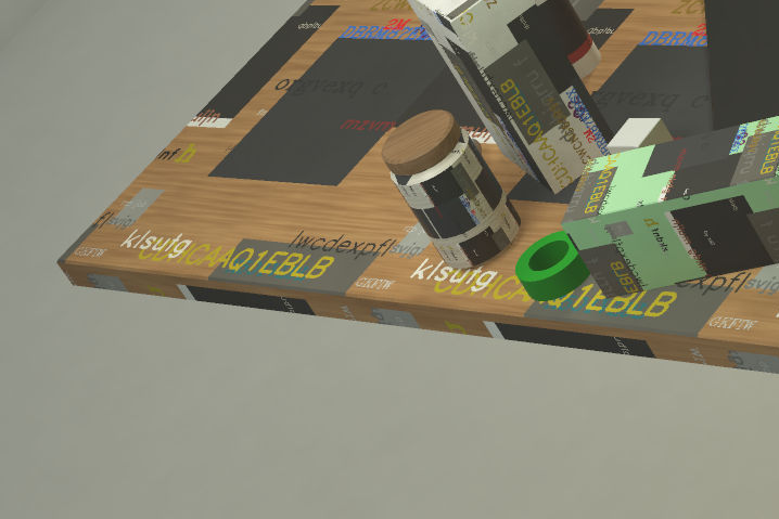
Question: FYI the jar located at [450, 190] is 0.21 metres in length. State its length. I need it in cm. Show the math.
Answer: Actual size = 21.0 cm (from the question)
There's nothing to calculate: the length is 21.0 cm.
